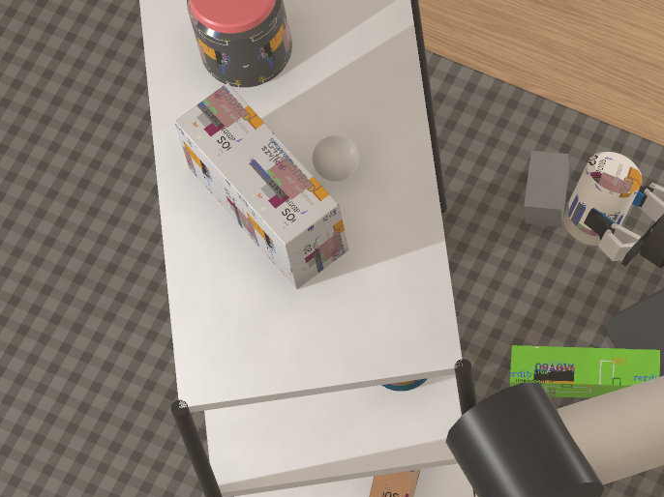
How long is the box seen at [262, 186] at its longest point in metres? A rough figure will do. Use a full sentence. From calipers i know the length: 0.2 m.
The span of the box seen at [262, 186] along its longest direction is 0.2 m.
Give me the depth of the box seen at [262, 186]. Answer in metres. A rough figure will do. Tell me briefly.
The box seen at [262, 186] sits 2.8 m from the camera.
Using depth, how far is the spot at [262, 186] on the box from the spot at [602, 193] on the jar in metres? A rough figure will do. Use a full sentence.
The distance from the spot at [262, 186] on the box to the spot at [602, 193] on the jar is 0.7 m.
